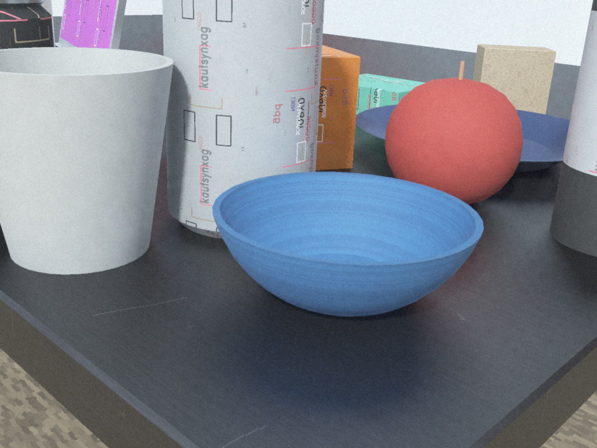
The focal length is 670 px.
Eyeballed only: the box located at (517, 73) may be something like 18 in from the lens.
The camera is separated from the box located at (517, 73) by 24.1 in.
